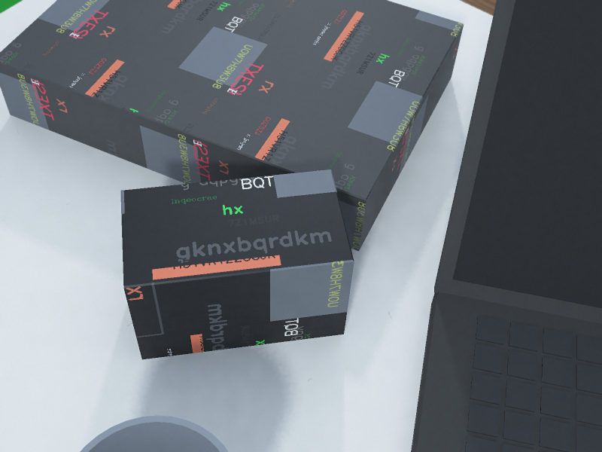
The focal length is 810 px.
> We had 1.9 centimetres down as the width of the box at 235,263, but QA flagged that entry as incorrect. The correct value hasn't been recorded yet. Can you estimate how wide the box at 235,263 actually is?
11.7 centimetres
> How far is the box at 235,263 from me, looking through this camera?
41.2 centimetres
